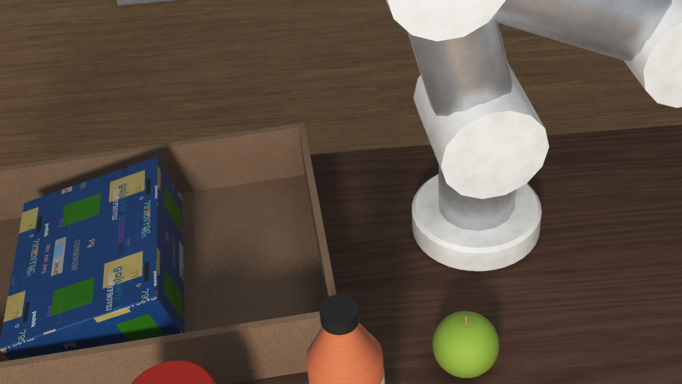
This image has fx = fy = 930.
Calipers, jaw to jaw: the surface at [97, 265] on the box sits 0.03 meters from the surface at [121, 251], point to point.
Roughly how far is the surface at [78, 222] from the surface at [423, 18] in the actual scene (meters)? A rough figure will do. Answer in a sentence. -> Measured point to point, the surface at [78, 222] and the surface at [423, 18] are 0.49 meters apart.
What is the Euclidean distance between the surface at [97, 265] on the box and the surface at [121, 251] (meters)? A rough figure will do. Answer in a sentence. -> The distance from the surface at [97, 265] on the box to the surface at [121, 251] is 0.03 meters.
